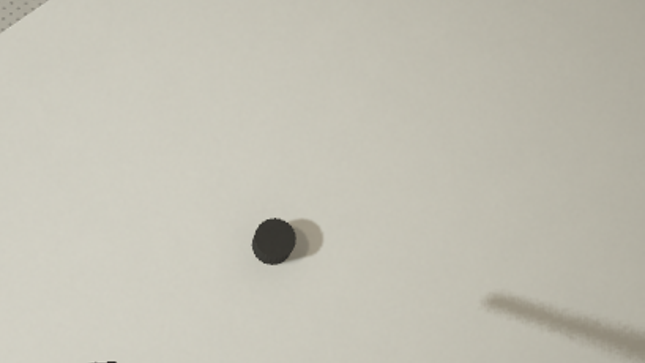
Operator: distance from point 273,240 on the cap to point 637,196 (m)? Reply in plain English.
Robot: I'd say 0.243 meters.
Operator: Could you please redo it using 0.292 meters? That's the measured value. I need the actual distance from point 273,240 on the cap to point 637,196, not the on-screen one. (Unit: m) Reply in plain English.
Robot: It's 0.292 meters.
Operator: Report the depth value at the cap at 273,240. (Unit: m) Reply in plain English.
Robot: 0.318 meters.
